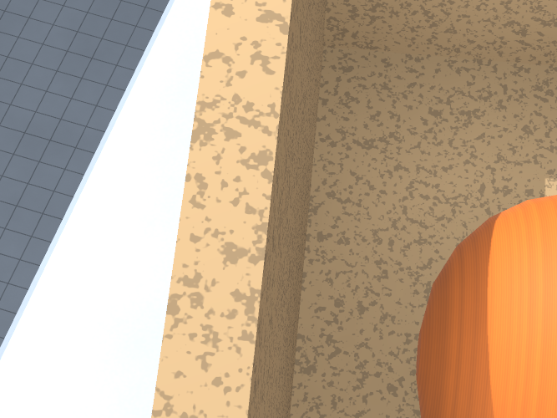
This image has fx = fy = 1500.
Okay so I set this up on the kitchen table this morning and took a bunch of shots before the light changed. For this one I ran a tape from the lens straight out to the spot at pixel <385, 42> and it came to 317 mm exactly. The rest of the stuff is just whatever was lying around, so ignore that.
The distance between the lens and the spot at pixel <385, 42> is 317 mm.
